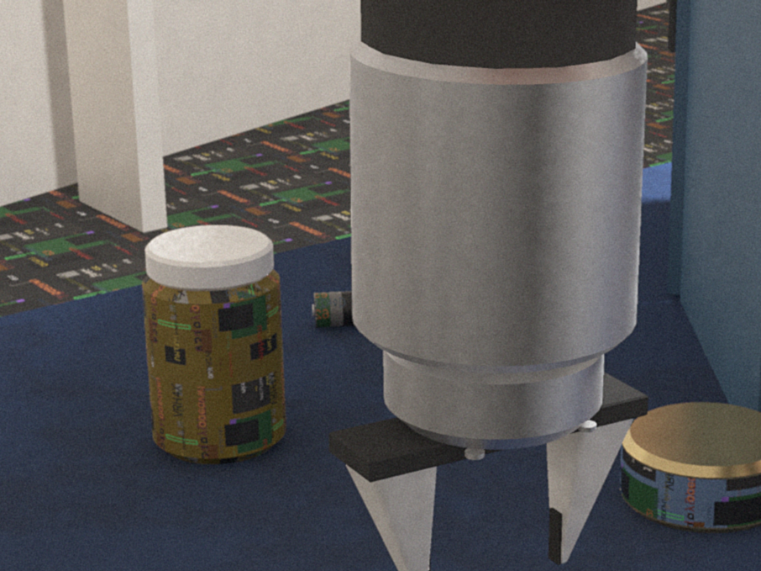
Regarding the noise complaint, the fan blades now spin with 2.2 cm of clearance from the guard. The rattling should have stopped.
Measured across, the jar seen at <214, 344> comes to 6.7 cm.
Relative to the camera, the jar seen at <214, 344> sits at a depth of 94.3 cm.
